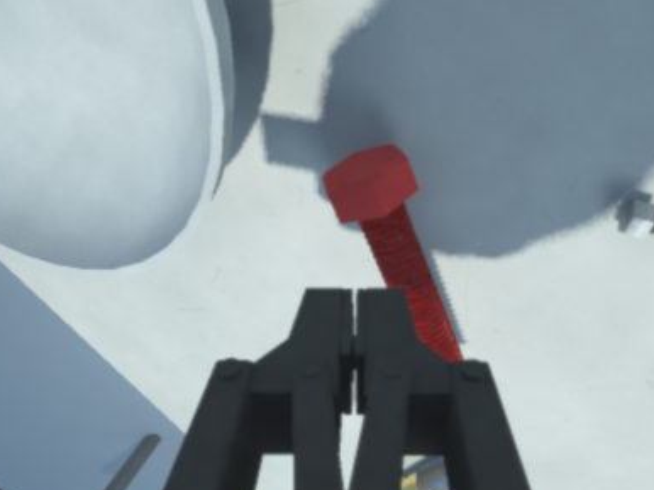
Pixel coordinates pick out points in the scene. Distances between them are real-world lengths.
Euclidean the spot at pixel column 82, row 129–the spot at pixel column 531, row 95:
157 mm
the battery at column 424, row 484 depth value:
230 mm
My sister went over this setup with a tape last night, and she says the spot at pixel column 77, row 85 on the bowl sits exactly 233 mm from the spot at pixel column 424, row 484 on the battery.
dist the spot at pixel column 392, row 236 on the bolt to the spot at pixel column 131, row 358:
218 mm
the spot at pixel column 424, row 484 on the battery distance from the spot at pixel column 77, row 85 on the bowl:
233 mm
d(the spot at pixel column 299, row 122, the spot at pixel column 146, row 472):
2871 mm
